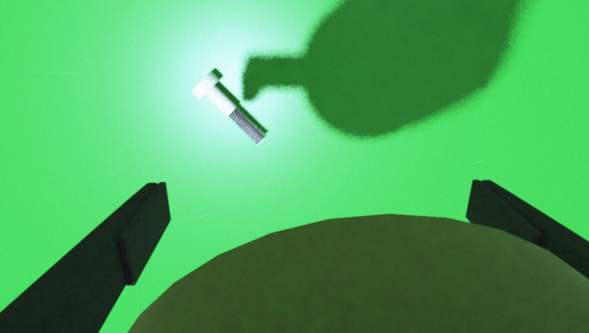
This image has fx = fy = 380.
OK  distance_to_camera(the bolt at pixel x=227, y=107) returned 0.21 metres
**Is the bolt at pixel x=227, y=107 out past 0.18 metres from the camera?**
Yes.

